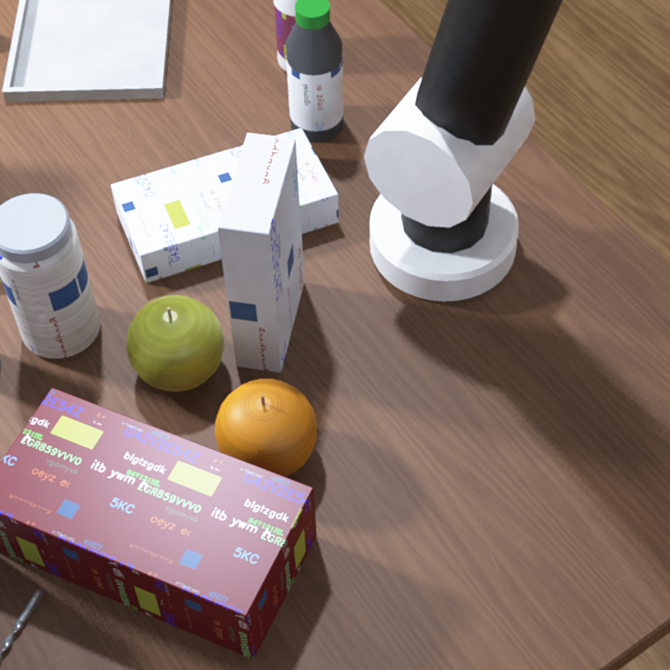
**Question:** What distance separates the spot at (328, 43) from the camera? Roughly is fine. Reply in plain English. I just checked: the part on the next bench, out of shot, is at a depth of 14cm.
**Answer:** Measured from the camera, the spot at (328, 43) is 114cm away.

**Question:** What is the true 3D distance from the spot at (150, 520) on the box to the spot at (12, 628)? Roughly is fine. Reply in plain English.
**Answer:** The direct distance between the spot at (150, 520) on the box and the spot at (12, 628) works out to 14cm.

